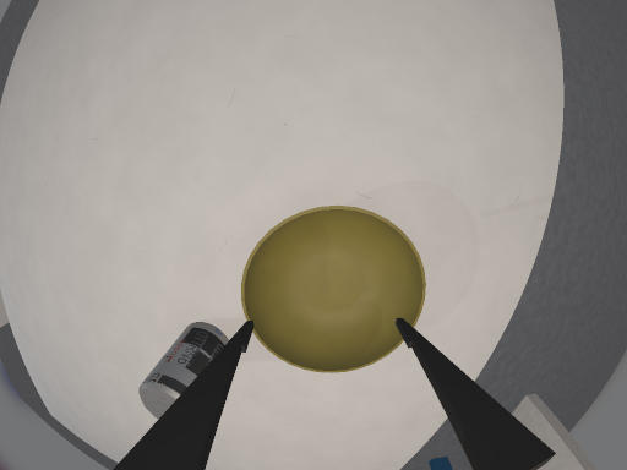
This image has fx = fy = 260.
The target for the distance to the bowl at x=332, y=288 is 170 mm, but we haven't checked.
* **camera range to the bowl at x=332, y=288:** 269 mm.
